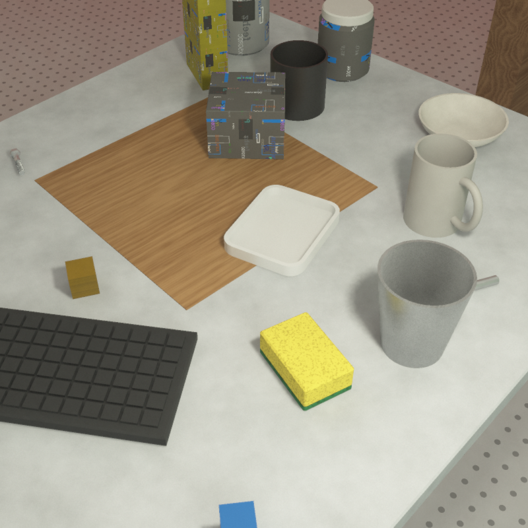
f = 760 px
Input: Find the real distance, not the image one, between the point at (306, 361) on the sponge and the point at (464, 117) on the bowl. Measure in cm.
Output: Approximately 51.9 centimeters
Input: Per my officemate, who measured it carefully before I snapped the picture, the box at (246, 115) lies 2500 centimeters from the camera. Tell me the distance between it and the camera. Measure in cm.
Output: 2500 centimeters can't be right. It looks like about 96.5 centimeters.
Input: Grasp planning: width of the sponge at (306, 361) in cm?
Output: Approximately 6.2 centimeters
